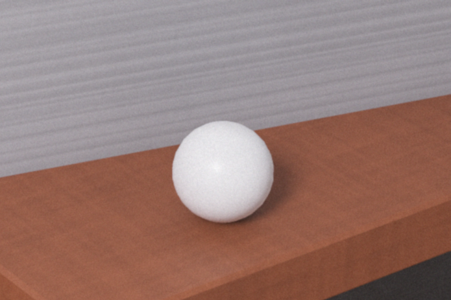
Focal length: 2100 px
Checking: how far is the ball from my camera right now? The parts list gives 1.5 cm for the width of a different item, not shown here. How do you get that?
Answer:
Actual span ≈ 4.2 cm
Endpoints: (172, 171), (272, 171)
Apparent span = 272 − 172 = 100 px
Depth = focal length × actual span ÷ apparent span = 2100 × 4.2 ÷ 100 = 88.2 cm
